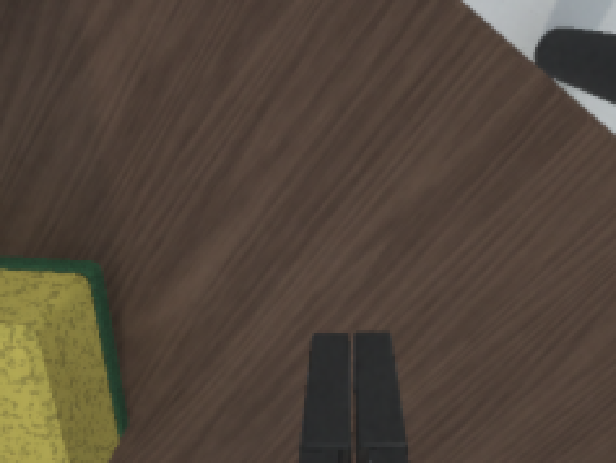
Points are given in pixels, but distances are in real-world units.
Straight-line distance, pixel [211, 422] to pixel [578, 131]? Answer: Straight-line distance, pixel [211, 422] to pixel [578, 131]: 0.139 meters.
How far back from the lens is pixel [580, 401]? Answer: The depth at pixel [580, 401] is 0.146 meters.
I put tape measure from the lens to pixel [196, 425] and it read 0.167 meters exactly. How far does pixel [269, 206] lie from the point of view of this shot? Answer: Seen from the camera, pixel [269, 206] lies at a depth of 0.13 meters.
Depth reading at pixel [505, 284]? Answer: The distance from the camera to pixel [505, 284] is 0.131 meters.
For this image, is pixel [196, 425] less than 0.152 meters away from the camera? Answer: nope
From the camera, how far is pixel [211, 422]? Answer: The distance between the lens and pixel [211, 422] is 0.166 meters.
